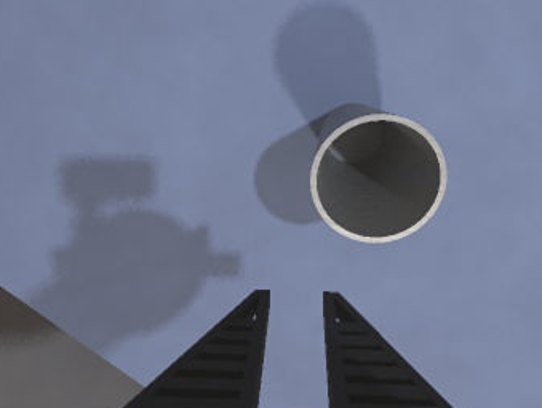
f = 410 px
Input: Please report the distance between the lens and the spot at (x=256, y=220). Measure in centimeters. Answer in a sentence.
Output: In camera coordinates, the spot at (x=256, y=220) has a depth of 32.9 cm.
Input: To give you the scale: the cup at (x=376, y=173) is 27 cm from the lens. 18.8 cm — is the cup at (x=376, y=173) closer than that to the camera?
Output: no
